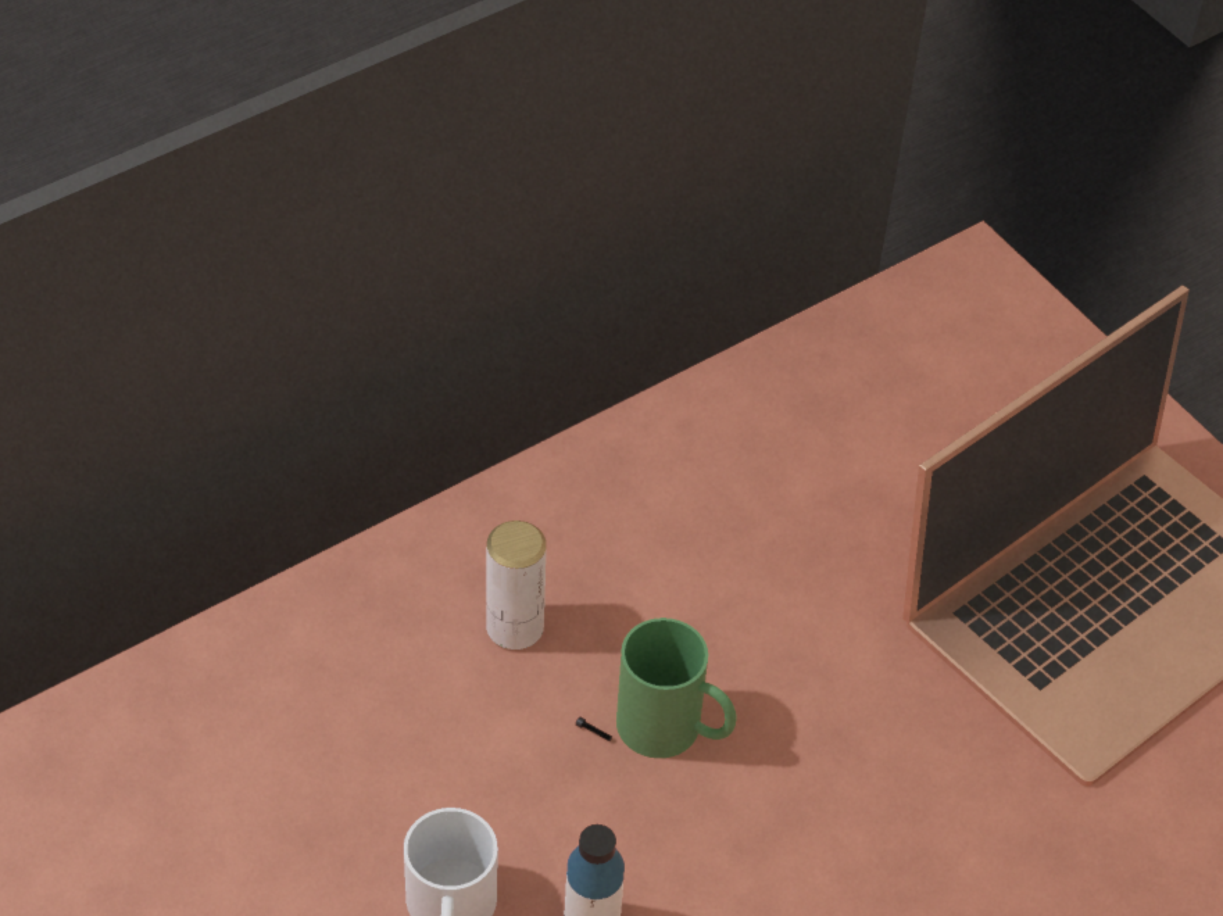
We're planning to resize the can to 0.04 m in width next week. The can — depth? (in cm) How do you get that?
Actual size ≈ 5.2 cm
Endpoints: (486, 584), (544, 584)
Apparent size = 544 − 486 = 58 px
Focal length ≈ 2500 px
Distance from the camera = focal length × actual size / apparent size = 2500 × 5.2 / 58 = 224.1 cm
